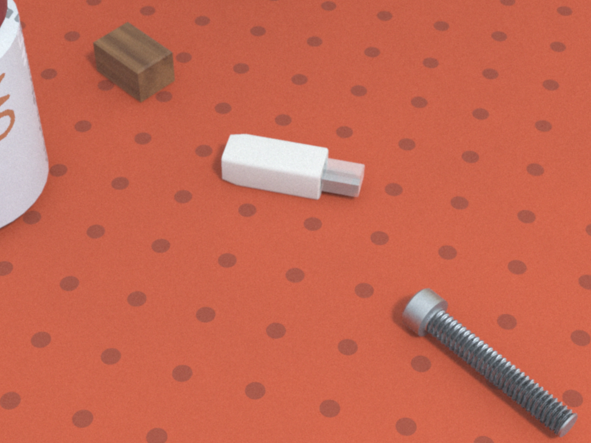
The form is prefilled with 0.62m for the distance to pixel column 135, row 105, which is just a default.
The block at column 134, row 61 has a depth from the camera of 0.49m.
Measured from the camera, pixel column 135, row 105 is 0.5m away.
